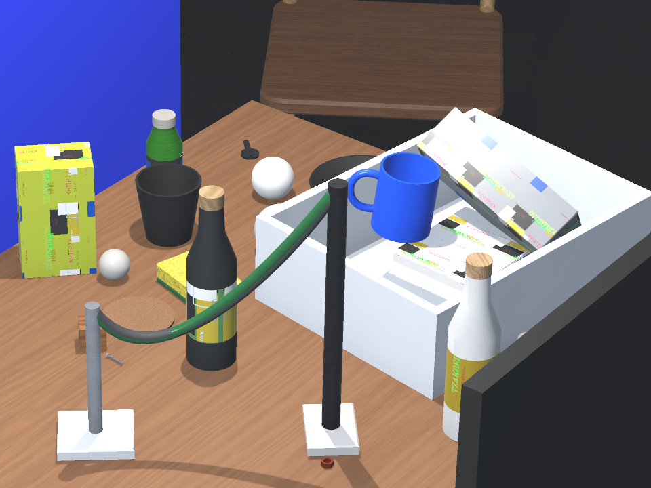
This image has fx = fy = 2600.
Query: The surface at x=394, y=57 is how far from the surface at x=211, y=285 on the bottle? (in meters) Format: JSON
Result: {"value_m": 1.85}
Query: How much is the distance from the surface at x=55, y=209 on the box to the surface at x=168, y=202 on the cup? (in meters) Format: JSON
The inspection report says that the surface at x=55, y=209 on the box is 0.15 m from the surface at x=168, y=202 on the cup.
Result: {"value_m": 0.15}
